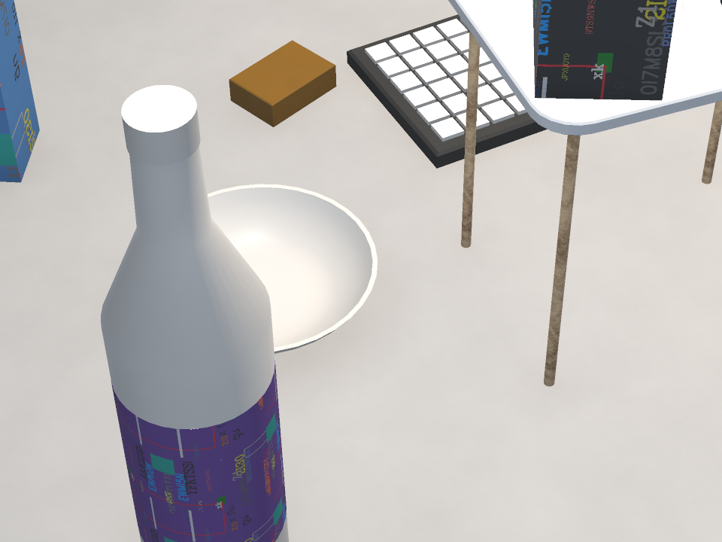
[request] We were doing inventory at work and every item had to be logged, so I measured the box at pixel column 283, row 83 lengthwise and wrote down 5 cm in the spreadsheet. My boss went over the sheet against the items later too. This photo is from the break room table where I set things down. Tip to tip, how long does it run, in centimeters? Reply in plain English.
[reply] You said it's 5 cm.
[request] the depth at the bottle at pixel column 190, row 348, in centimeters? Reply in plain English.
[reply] The depth is 52 cm.
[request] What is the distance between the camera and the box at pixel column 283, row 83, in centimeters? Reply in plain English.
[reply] Depth: 84 cm.
